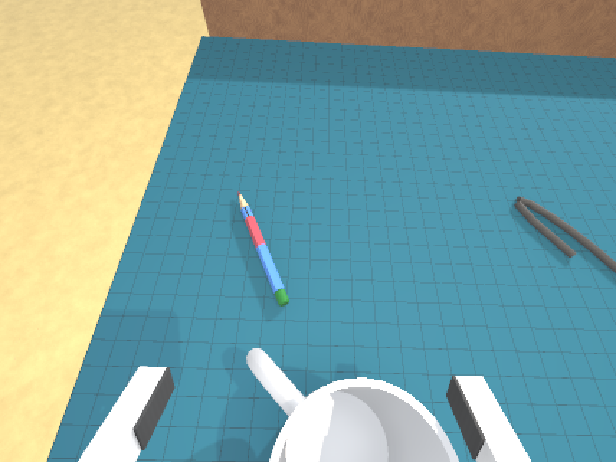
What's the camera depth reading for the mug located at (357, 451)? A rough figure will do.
18 centimetres.
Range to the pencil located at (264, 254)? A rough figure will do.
24 centimetres.
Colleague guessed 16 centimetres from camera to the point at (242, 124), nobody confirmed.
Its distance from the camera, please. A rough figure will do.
33 centimetres.
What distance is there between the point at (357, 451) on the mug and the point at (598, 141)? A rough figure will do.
41 centimetres.
